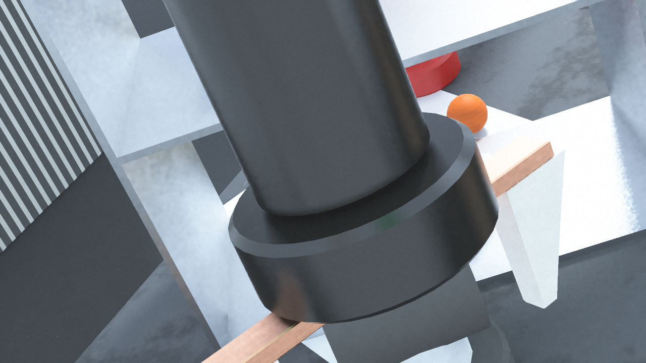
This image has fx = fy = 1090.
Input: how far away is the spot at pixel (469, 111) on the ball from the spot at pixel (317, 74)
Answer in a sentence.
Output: The vector from the spot at pixel (469, 111) on the ball to the spot at pixel (317, 74) has a length of 862 millimetres.
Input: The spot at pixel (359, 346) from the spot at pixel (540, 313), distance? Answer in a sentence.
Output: A string stretched from the spot at pixel (359, 346) to the spot at pixel (540, 313) would measure 205 millimetres.
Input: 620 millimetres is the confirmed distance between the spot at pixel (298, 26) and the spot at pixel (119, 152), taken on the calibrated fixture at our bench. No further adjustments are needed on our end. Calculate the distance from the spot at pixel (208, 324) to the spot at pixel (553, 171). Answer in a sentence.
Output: As the crow flies, the spot at pixel (208, 324) to the spot at pixel (553, 171) is 651 millimetres.
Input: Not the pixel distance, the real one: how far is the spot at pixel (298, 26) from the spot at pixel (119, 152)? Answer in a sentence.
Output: The vector from the spot at pixel (298, 26) to the spot at pixel (119, 152) has a length of 620 millimetres.
